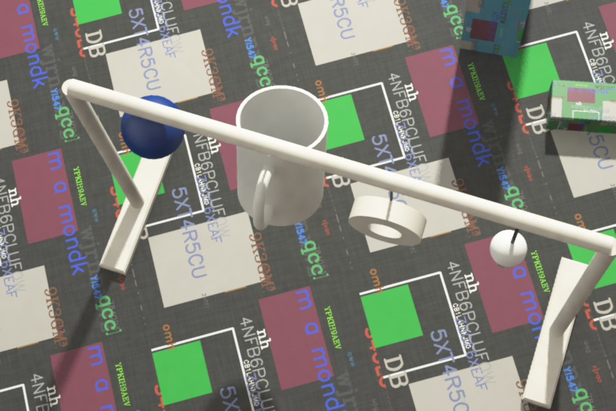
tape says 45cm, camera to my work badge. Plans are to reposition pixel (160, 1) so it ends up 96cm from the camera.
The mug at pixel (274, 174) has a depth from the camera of 108cm.
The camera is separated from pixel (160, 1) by 145cm.
